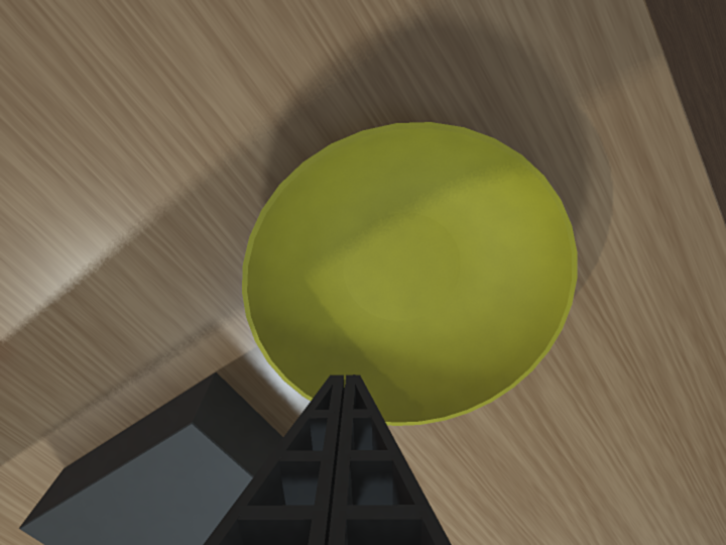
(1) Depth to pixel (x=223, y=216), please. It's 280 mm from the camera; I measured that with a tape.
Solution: 280 mm
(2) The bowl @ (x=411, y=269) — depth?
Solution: roughly 295 mm
